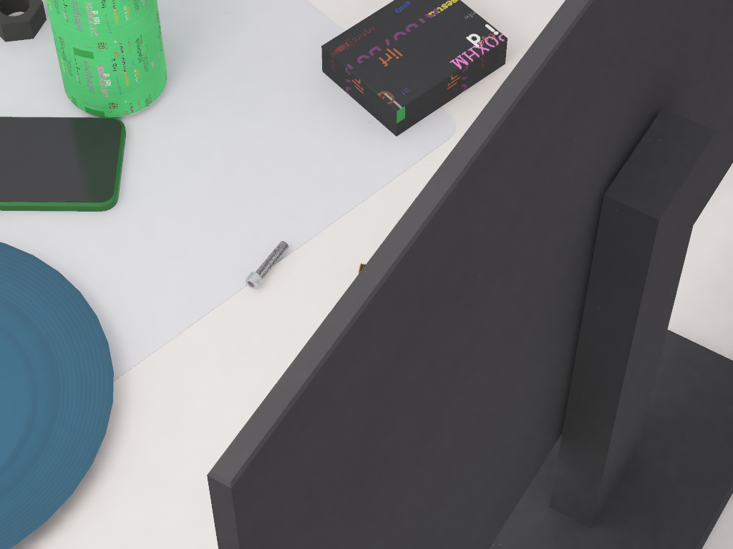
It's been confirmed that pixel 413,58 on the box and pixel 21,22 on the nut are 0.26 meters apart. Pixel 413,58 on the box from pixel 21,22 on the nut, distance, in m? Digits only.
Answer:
0.26
